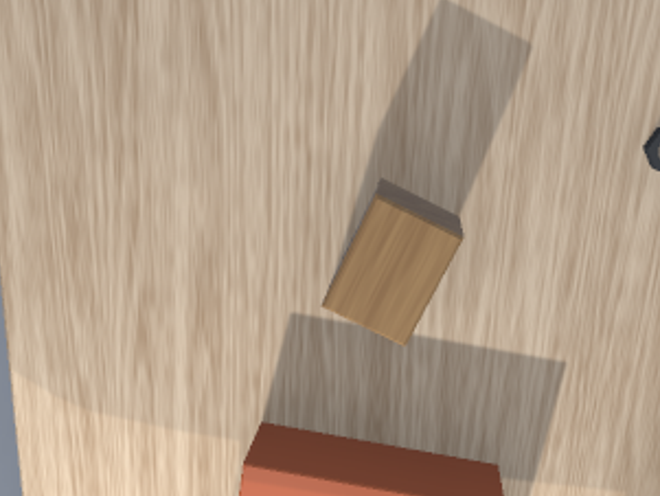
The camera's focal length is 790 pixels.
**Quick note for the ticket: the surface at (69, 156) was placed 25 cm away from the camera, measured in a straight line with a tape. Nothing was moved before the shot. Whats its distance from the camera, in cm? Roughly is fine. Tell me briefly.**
The surface at (69, 156) is at a depth of 25 cm.

